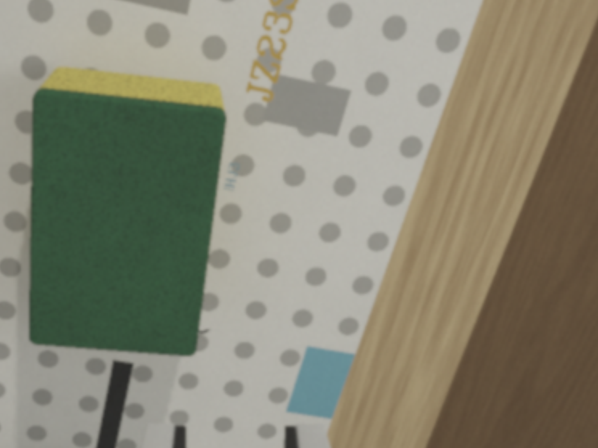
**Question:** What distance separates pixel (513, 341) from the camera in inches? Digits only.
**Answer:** 51.2

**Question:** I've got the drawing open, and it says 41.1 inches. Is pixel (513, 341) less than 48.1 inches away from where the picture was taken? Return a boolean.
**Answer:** true

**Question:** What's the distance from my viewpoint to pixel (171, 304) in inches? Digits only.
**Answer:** 7.5

